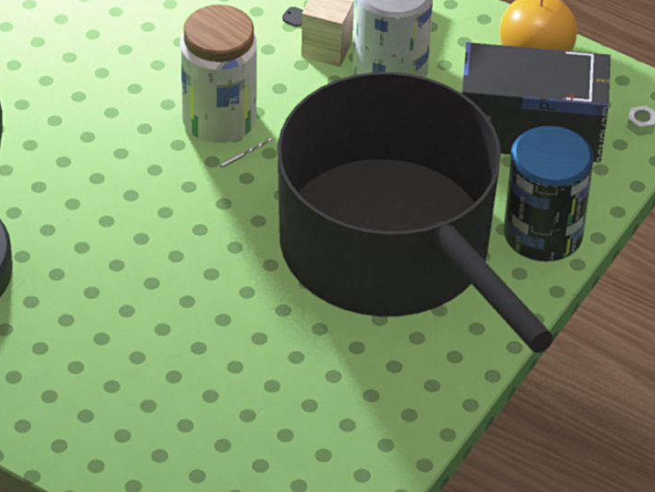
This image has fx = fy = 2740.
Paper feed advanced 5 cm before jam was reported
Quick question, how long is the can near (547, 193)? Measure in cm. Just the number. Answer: 13
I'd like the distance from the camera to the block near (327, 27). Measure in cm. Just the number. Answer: 266
